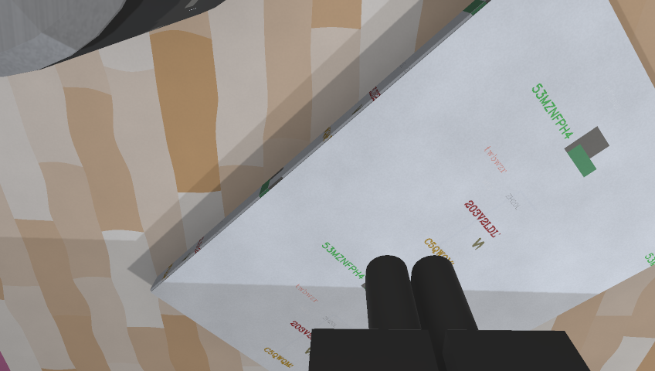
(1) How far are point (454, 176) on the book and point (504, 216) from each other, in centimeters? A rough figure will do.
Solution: 4
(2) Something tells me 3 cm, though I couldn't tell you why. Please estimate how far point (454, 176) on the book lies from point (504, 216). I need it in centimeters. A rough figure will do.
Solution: 4
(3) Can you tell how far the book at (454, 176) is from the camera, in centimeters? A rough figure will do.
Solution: 18
